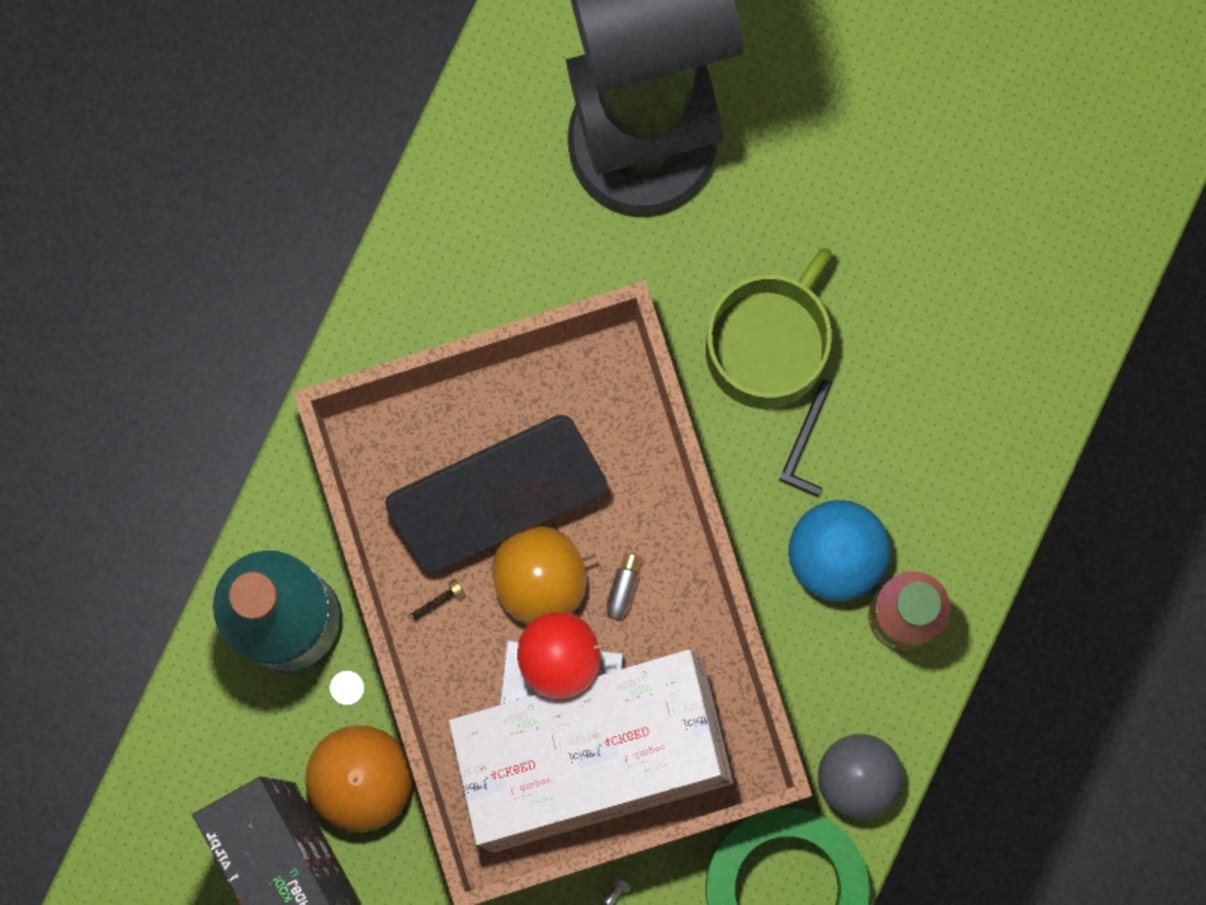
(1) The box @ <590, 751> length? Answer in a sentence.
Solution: The span of the box @ <590, 751> along its longest direction is 0.19 m.
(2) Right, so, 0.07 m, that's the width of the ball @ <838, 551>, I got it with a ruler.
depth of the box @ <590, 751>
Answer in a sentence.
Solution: Along the camera's viewing axis, the box @ <590, 751> is 2.66 m out.
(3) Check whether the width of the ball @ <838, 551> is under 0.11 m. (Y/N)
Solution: Y
